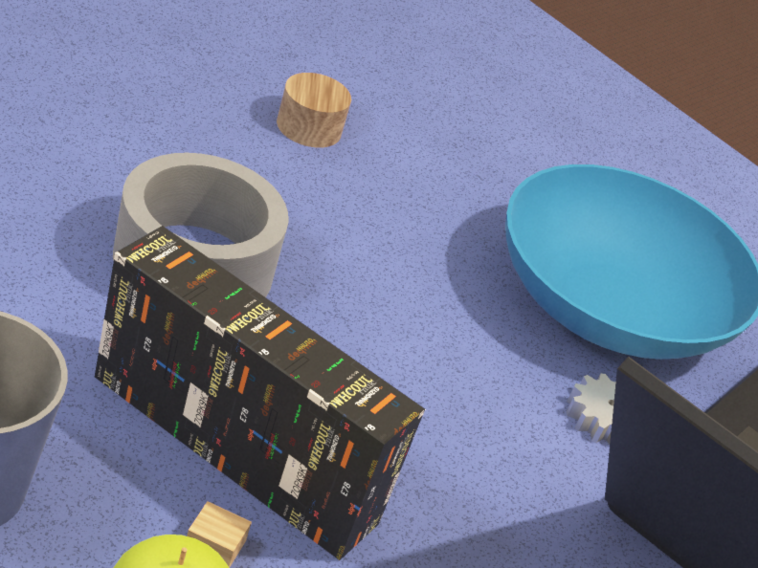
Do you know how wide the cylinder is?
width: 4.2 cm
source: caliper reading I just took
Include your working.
Actual size = 4.2 cm (from the question)
No estimate is needed, so the answer is 4.2 cm.
